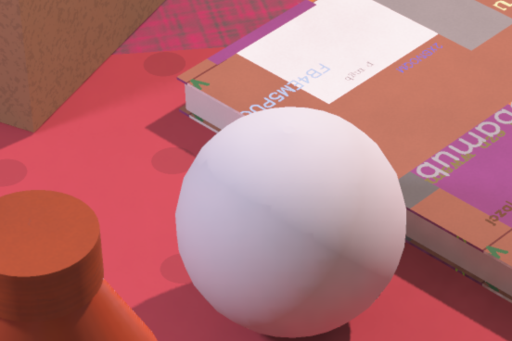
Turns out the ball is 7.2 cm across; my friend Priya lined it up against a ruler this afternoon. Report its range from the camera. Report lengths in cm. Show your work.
Physical size ~ 7.2 cm (as stated)
Edge pixels: (209, 140), (372, 303)
Size in the image = sqrt((372 - 209)**2 + (303 - 140)**2) = 231 px
Focal length ~ 2320 px
Depth = focal length * physical size / size in the image = 2320 * 7.2 / 231 = 72.3 cm
